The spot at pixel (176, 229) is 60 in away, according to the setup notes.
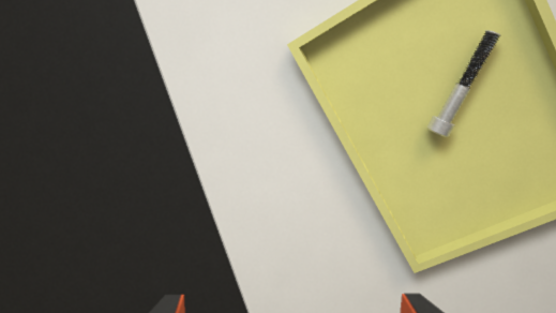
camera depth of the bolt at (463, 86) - 9.5 in
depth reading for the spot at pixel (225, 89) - 11 in
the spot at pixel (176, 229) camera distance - 60 in
